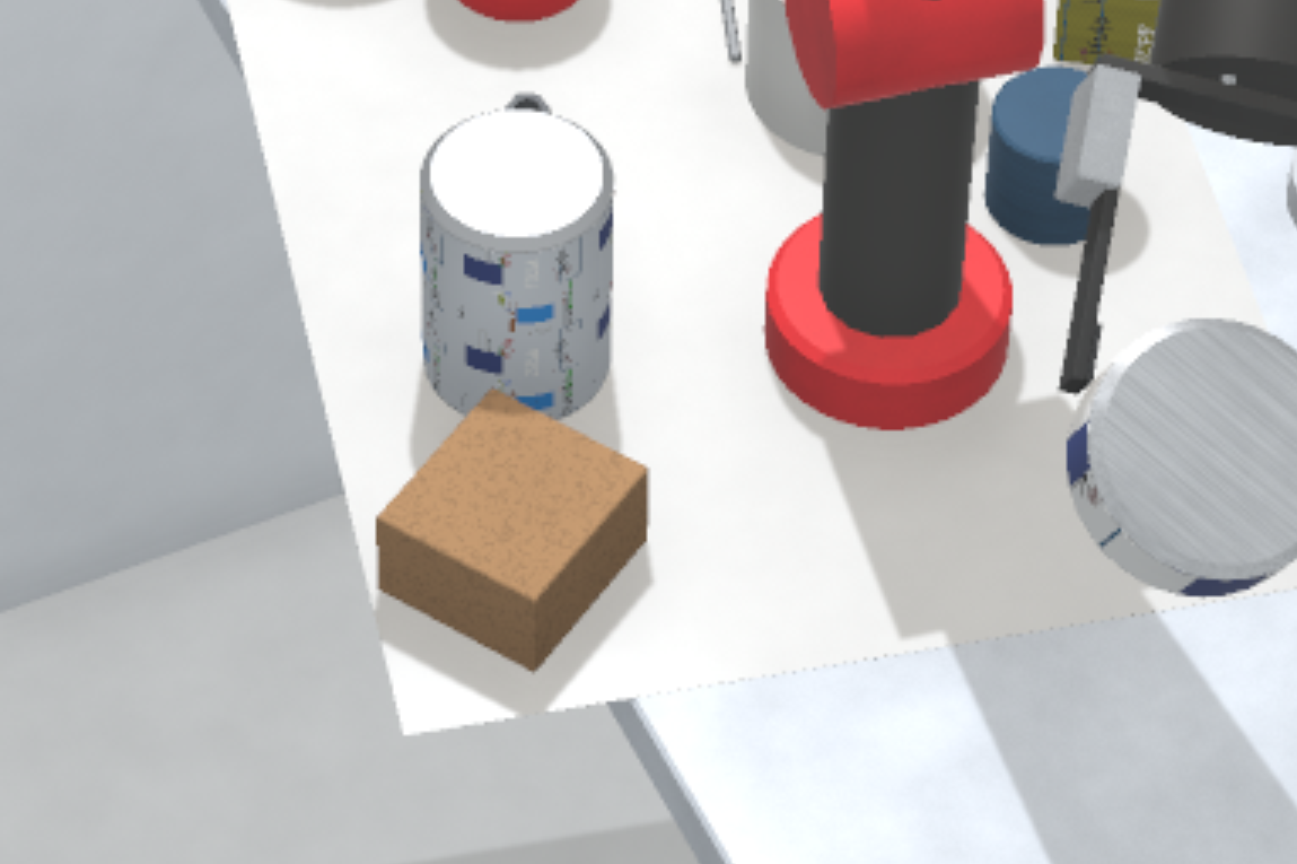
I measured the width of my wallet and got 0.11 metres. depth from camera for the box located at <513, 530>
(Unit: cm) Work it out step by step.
Real size ≈ 8.5 cm
Edge pixels: (414, 476), (611, 581)
Apparent size = √((611 - 414)² + (581 - 476)²) = 223 px
Focal length ≈ 5590 px
Distance = focal length · real size / apparent size = 5590 · 8.5 / 223 = 213.1 cm
